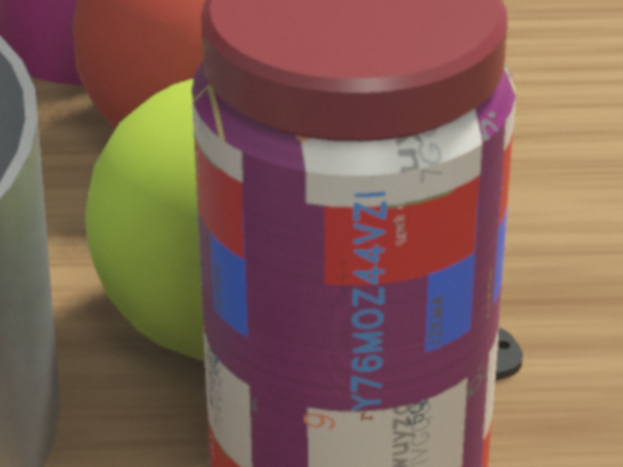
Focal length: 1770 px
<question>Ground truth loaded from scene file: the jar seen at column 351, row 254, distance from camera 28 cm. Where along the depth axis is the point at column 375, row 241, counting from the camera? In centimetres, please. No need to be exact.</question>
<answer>28 cm</answer>
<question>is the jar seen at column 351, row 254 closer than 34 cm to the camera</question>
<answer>yep</answer>
